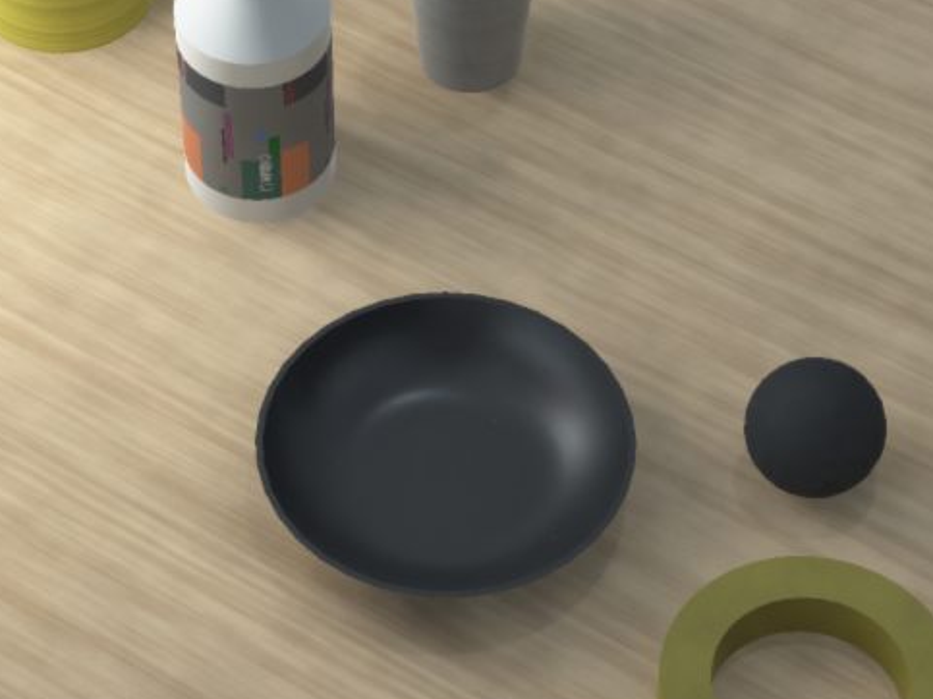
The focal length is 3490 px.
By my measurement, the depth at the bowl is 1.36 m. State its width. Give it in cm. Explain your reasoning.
Depth ≈ 136.0 cm (your figure)
Endpoints: (255, 445), (634, 445)
Apparent size = 634 − 255 = 379 px
Physical size = depth × apparent size / focal length = 136.0 × 379 / 3490 = 14.8 cm
